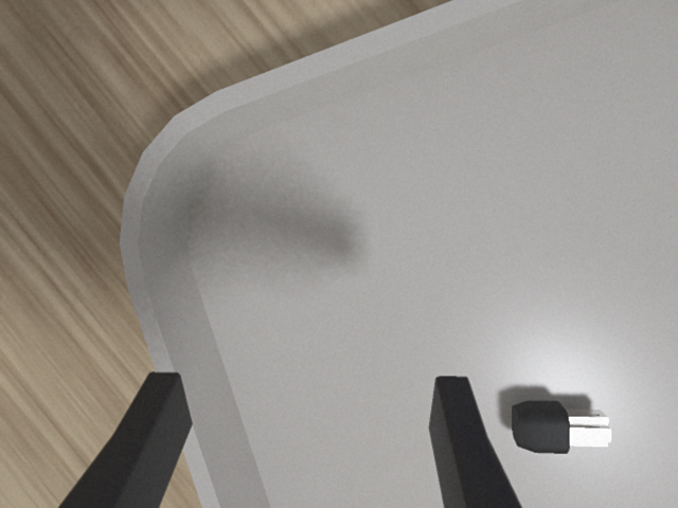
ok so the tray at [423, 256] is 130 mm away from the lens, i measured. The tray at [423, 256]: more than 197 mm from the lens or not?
Nope.
